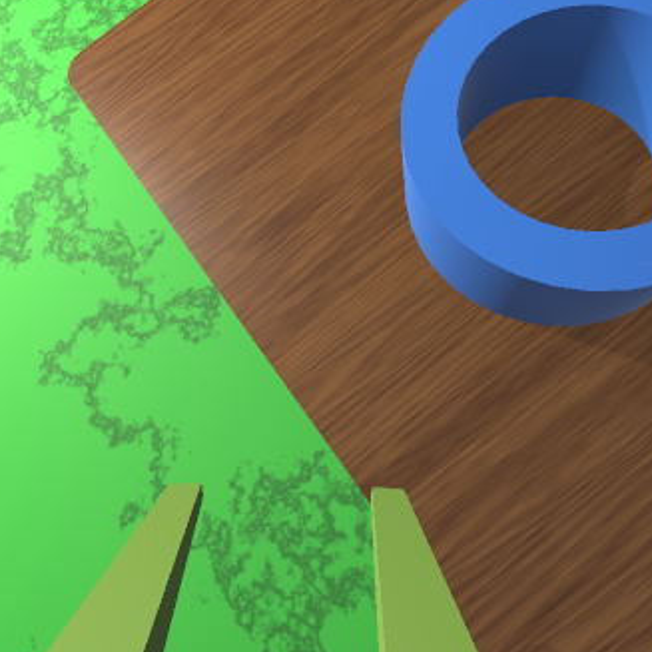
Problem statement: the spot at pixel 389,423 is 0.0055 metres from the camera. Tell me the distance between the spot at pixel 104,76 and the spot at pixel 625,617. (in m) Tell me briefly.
Approximately 0.295 metres.
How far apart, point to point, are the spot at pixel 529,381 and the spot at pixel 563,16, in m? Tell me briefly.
About 0.121 metres.
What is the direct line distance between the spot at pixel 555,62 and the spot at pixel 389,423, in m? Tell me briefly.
Roughly 0.143 metres in a straight line.
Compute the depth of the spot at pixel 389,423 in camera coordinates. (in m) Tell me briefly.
It looks closer to 0.195 metres, so I'd double-check that 0.0055 metres.
